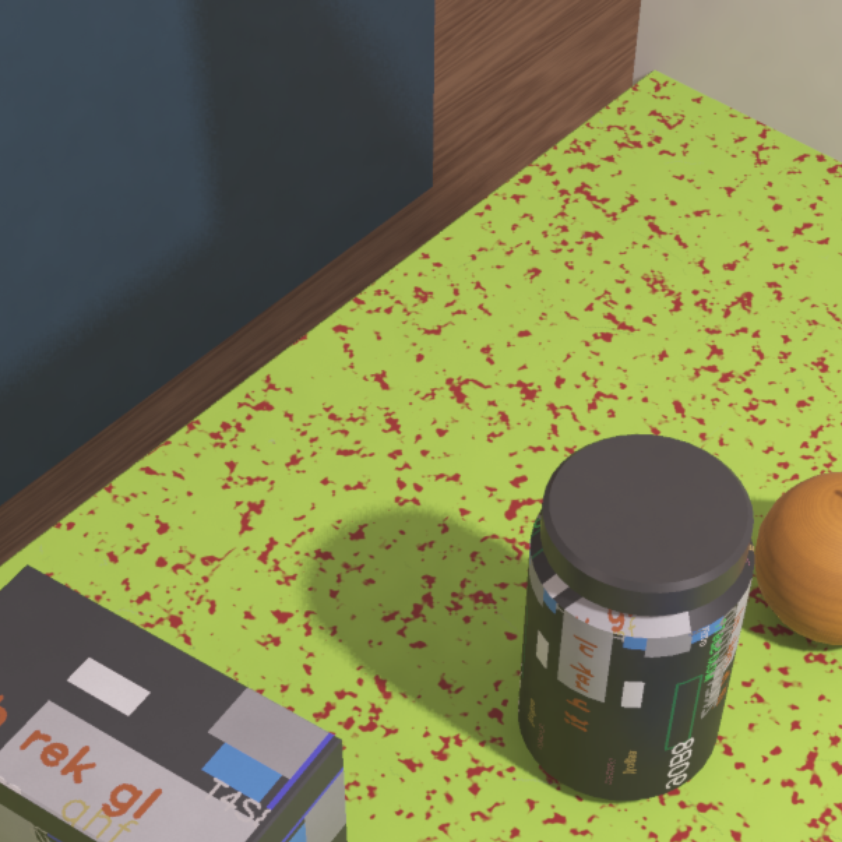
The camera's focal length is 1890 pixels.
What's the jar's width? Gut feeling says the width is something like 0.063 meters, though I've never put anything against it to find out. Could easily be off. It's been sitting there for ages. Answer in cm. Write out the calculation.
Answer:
Distance ≈ 58.3 cm
Opposite edges: (527, 596), (738, 638)
Apparent size = √((738 − 527)² + (638 − 596)²) = 215 px
Physical size = distance × apparent size / focal length = 58.3 × 215 / 1890 = 6.6 cm
